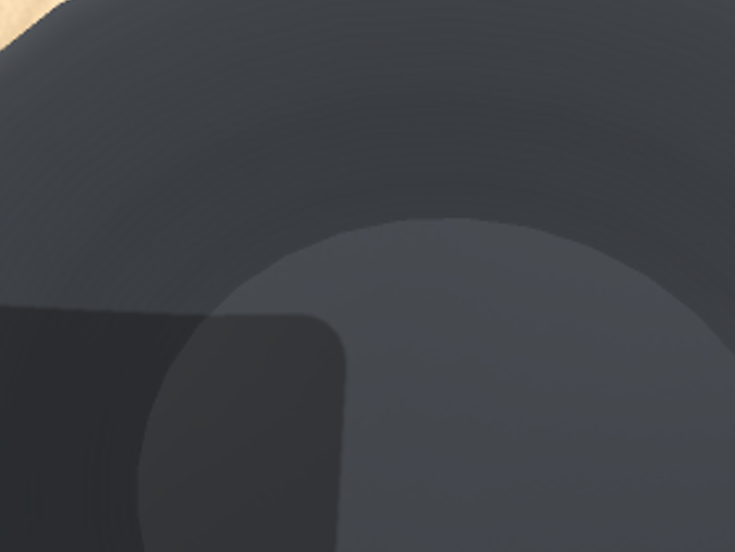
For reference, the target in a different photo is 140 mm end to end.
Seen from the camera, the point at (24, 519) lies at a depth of 142 mm.
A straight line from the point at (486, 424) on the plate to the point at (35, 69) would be 63 mm long.
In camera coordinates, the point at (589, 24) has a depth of 105 mm.
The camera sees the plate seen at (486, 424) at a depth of 133 mm.
